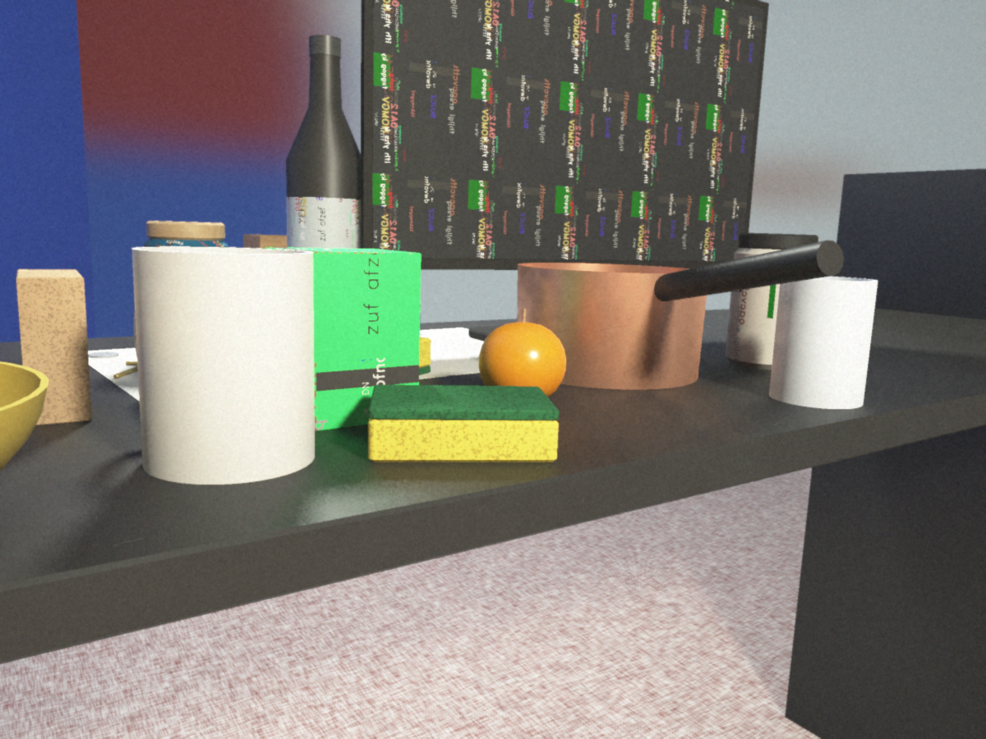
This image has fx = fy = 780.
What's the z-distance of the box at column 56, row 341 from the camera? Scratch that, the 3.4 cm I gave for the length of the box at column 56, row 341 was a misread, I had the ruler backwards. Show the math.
Physical span ≈ 9.4 cm
Edge pixels: (49, 269), (58, 423)
Apparent span = √((58 - 49)² + (423 - 269)²) = 154 px
Depth = focal length × physical span / apparent span = 780 × 9.4 / 154 = 47.6 cm
